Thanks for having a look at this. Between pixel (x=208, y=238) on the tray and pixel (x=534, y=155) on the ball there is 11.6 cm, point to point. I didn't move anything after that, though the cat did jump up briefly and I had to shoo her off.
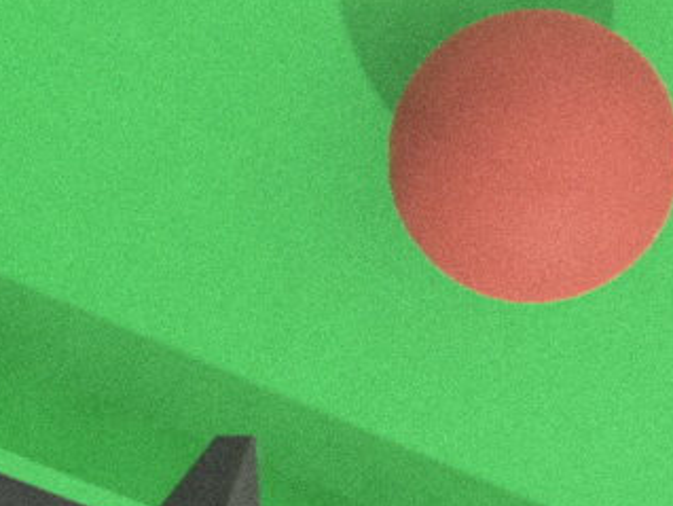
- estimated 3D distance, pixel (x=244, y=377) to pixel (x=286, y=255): 4.3 cm
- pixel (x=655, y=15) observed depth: 23.8 cm
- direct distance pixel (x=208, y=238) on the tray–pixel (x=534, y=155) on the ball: 11.6 cm
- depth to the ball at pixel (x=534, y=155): 18.4 cm
